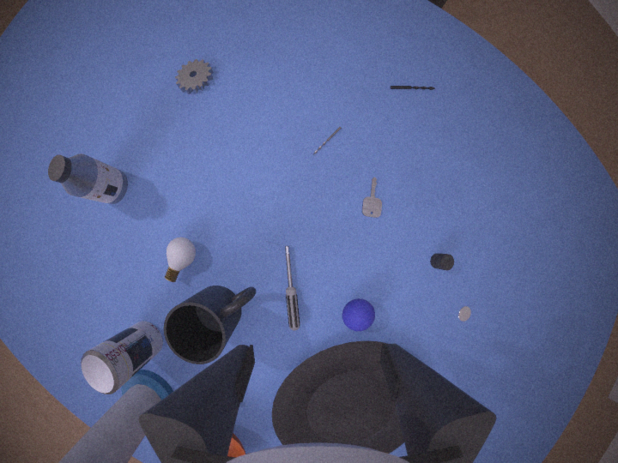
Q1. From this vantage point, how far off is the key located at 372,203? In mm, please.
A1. I'd say 372 mm.

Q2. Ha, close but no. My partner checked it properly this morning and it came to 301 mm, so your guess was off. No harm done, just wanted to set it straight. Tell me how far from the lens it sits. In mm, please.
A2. Using the given value, 301 mm.

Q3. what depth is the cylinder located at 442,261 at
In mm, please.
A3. 283 mm.

